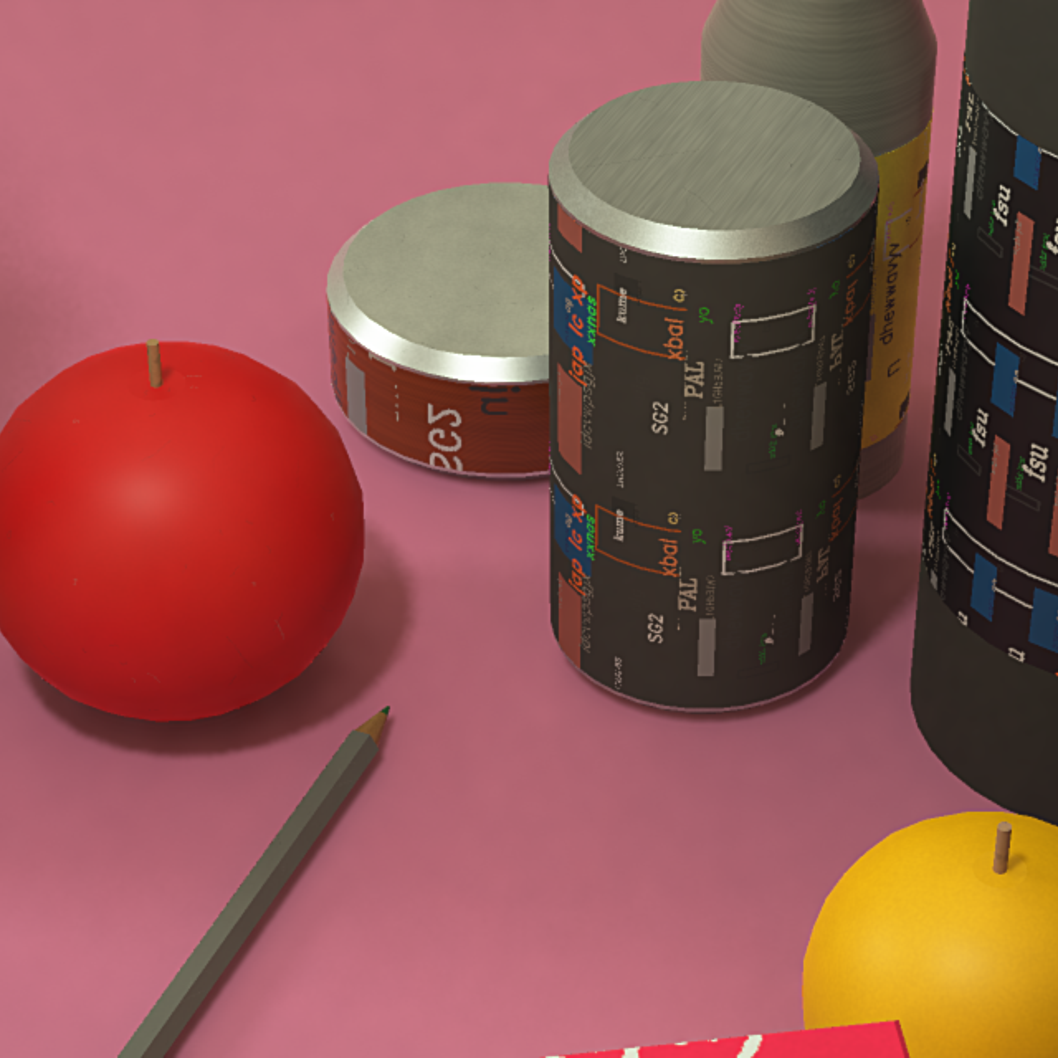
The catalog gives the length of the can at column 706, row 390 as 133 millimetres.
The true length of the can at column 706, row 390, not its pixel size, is 133 millimetres.
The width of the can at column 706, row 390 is 64 millimetres.
